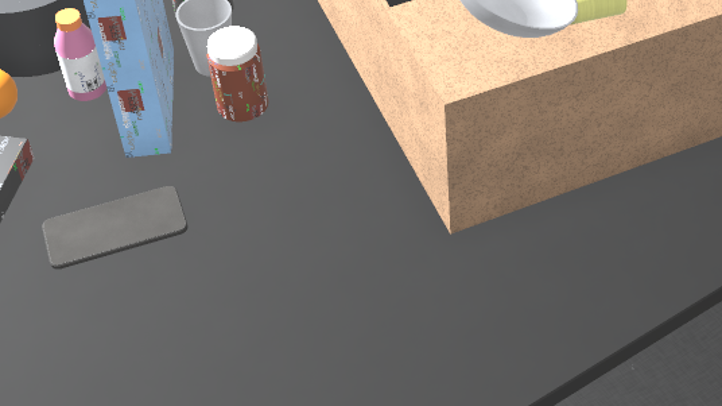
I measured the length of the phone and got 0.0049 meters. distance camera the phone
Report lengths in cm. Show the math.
0.0049 meters can't be right, so I'll go by the picture.
Actual span ≈ 15.9 cm
Edge pixels: (46, 246), (181, 207)
Apparent span = √((181 − 46)² + (246 − 207)²) = 141 px
Focal length ≈ 1460 px
Depth = focal length × actual span ÷ apparent span = 1460 × 15.9 ÷ 141 = 164.6 cm
